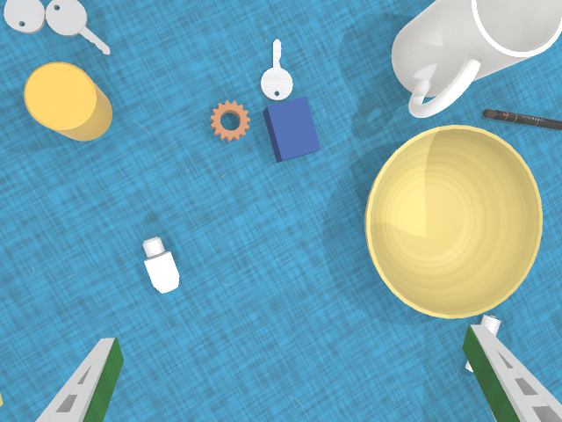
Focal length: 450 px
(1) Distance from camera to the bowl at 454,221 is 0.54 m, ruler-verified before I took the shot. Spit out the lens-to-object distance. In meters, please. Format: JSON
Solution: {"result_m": 0.54}
